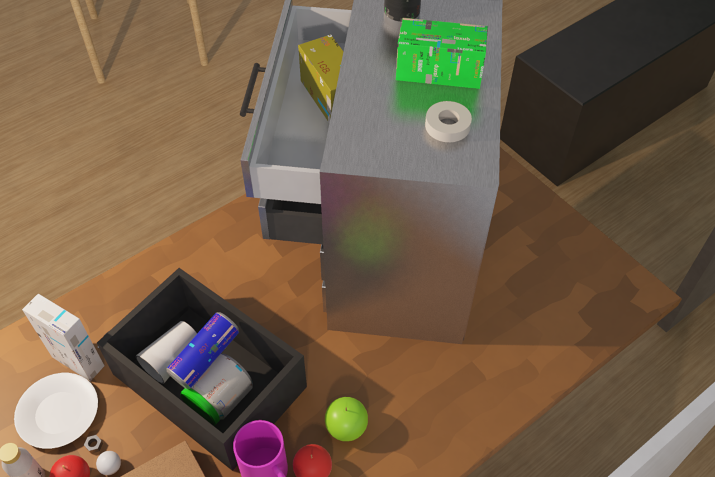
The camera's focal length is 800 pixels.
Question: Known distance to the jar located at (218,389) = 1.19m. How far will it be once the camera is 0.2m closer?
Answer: 0.99m

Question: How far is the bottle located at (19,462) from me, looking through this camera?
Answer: 1.11m

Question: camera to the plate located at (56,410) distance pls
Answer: 1.25m

